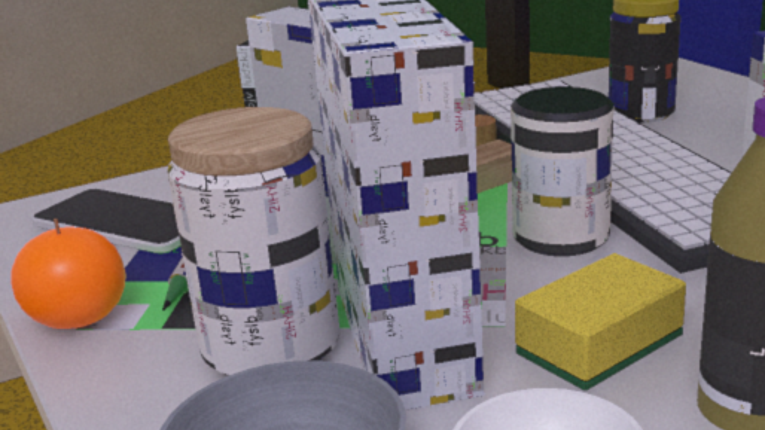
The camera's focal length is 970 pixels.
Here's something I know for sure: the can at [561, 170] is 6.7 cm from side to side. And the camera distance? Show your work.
True size = 6.7 cm (as stated)
Edges: (512, 171), (610, 171)
Size in the image = 610 - 512 = 98 px
Depth = focal length * true size / size in the image = 970 * 6.7 / 98 = 66.3 cm
